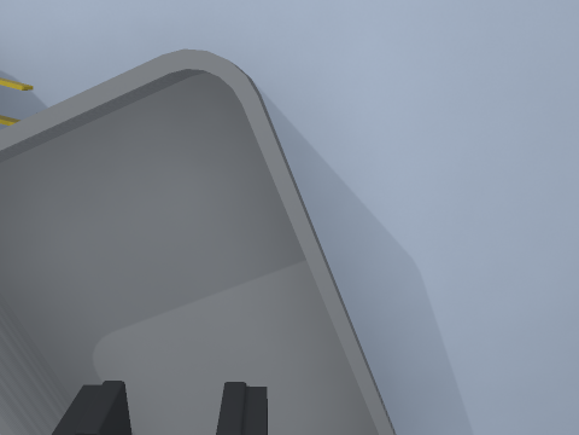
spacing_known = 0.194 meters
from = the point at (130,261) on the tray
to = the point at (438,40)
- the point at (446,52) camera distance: 0.2 meters.
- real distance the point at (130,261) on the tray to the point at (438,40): 0.194 meters.
